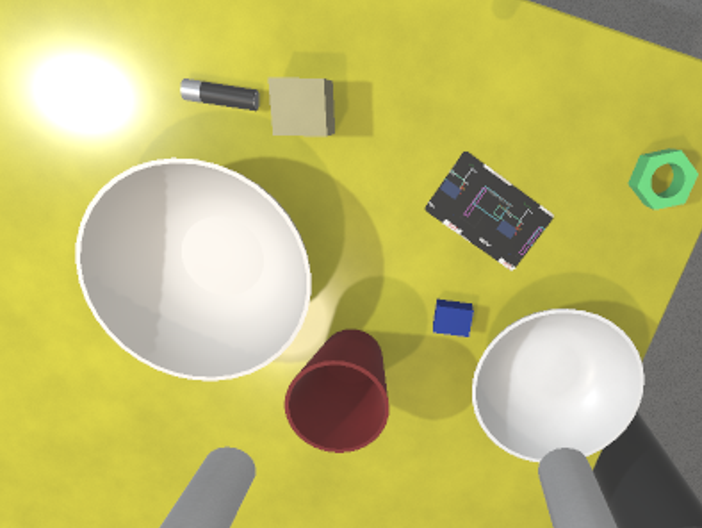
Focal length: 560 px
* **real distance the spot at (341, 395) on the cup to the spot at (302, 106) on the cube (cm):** 22.1
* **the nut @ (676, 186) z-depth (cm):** 38.4
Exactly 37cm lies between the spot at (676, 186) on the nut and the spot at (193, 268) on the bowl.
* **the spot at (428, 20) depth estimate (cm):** 38.8
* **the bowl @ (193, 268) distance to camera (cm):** 45.5
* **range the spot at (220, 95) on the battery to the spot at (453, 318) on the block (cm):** 22.9
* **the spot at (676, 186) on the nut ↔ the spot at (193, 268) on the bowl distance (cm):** 37
